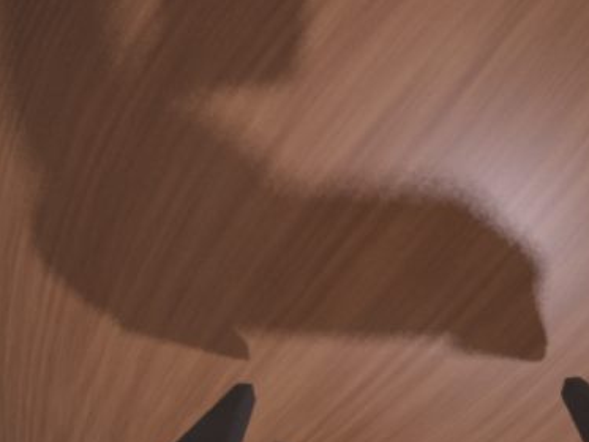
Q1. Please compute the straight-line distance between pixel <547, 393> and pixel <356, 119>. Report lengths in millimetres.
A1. 105 mm

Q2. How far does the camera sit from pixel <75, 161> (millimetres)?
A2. 111 mm

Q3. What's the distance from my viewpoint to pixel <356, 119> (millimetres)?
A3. 89 mm

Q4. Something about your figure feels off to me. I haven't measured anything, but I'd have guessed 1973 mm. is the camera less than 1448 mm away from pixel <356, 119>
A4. Yes

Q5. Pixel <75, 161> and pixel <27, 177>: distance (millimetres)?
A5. 29 mm

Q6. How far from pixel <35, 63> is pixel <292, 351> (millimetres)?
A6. 134 mm

